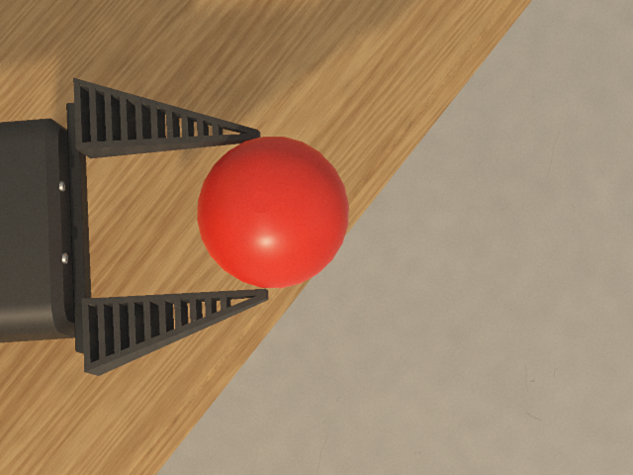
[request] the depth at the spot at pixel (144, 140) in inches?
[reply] 41 in.
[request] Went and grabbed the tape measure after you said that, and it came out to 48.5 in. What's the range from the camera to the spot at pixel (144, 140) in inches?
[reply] 48.5 in.
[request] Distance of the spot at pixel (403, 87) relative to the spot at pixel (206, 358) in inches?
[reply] 9 in.
